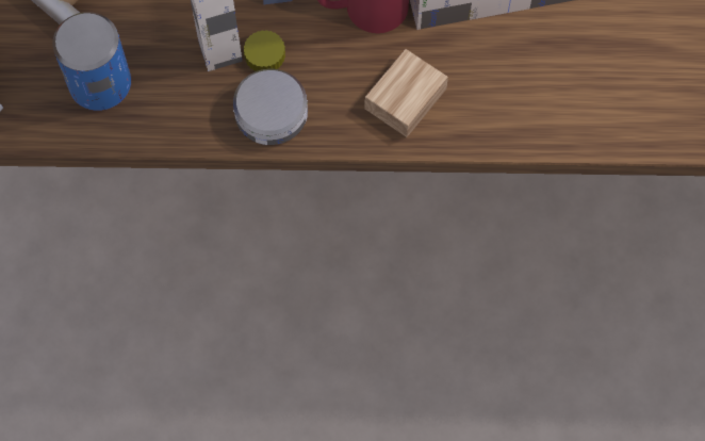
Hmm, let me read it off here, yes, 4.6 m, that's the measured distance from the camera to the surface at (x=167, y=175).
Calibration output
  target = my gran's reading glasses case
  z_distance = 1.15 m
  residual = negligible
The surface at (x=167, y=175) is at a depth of 4.6 m.
